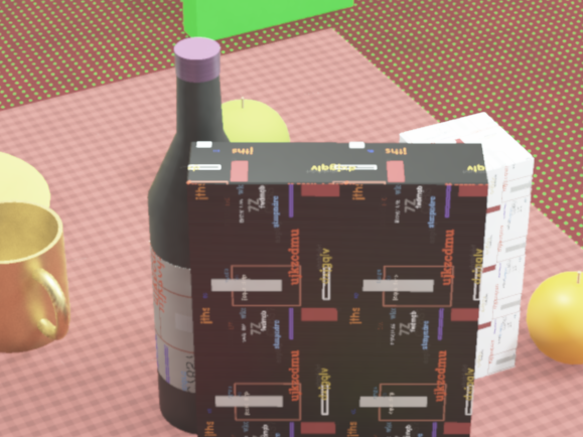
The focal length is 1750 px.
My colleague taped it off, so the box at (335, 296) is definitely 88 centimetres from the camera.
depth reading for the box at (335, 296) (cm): 88
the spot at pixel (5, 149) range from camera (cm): 124.9
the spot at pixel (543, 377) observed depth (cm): 103.9
